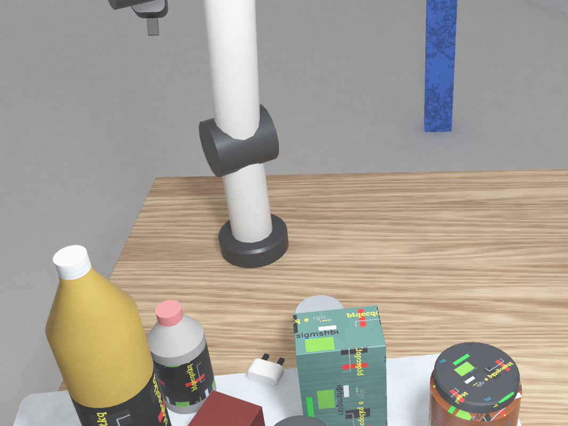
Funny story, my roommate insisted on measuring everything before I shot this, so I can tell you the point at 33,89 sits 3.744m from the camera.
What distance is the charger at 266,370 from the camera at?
Approx. 0.902m
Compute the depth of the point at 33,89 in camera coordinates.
3.744m
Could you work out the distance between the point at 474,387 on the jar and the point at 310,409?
Approx. 0.19m
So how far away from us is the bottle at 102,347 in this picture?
Approx. 0.664m
